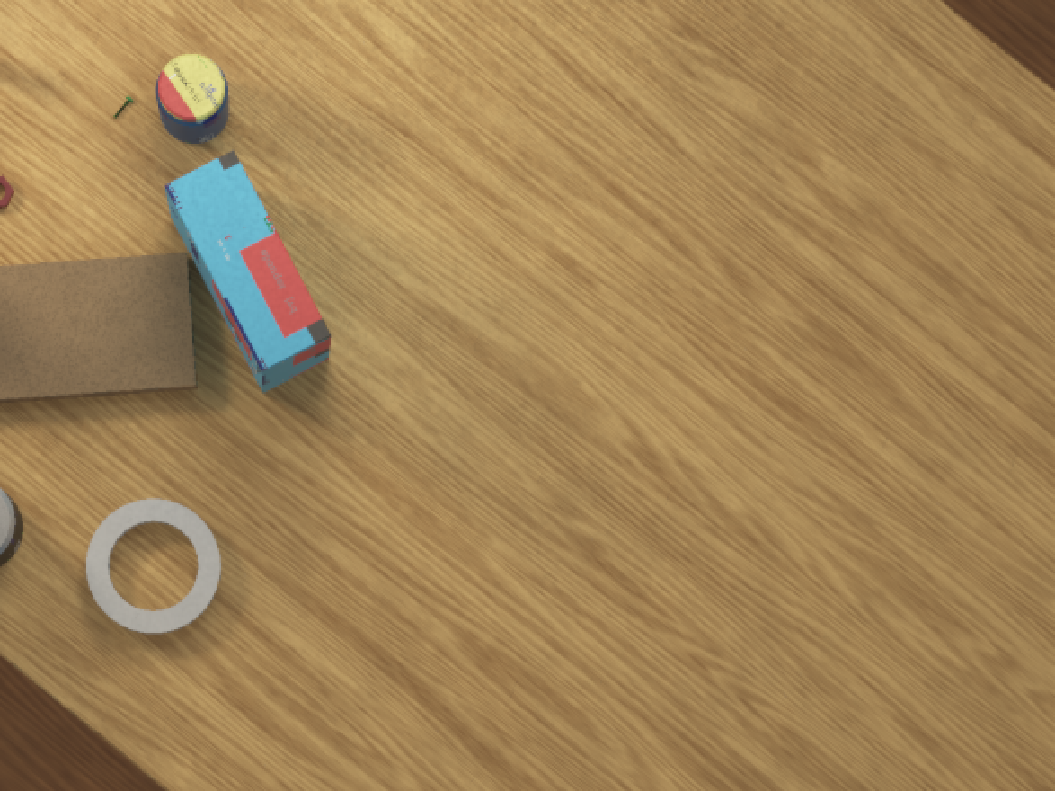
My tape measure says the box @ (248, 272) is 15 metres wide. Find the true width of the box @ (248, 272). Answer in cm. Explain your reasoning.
15 metres can't be right, so I'll go by the picture.
Depth ~ 312.8 cm
Endpoints: (211, 290), (286, 251)
Span in the image = sqrt((286 - 211)**2 + (290 - 251)**2) = 85 px
Focal length ~ 3900 px
True span = depth * span in the image / focal length = 312.8 * 85 / 3900 = 6.8 cm
